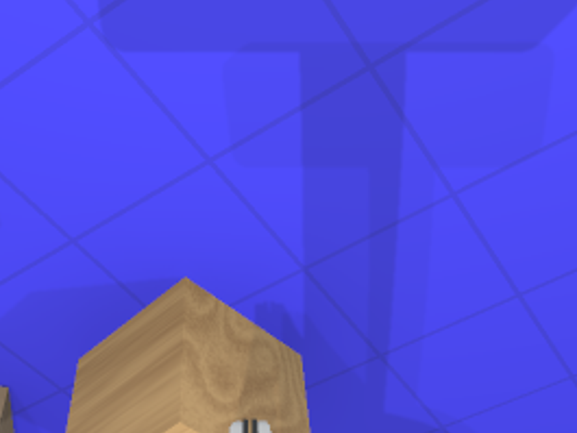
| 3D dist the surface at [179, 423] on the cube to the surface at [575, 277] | 115 mm |
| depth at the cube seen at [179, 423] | 169 mm |
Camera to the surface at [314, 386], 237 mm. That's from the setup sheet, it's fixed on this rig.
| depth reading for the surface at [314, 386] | 237 mm |
